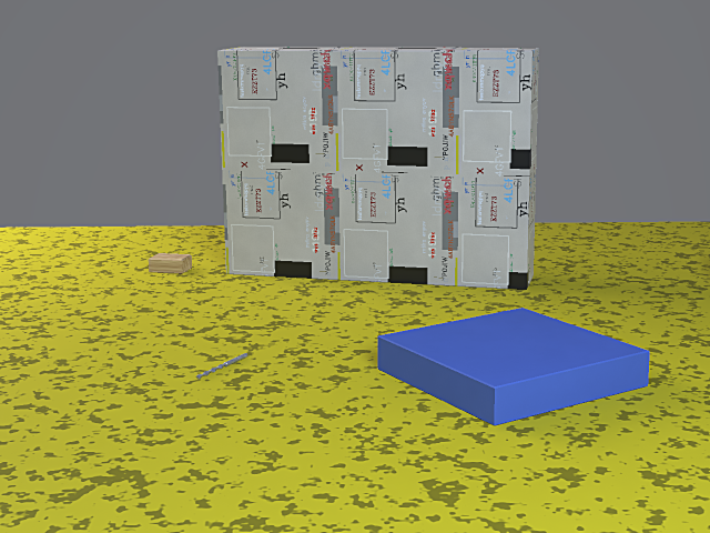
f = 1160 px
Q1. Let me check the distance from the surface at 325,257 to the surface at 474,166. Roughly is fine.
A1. Approximately 16 cm

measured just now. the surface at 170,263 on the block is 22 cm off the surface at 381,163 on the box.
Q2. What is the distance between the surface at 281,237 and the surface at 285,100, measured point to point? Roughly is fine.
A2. Approximately 12 cm

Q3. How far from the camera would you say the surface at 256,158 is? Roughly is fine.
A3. Approximately 103 cm

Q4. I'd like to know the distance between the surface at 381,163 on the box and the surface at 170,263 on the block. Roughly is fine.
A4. 22 cm

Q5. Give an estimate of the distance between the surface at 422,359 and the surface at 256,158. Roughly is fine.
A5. Approximately 35 cm

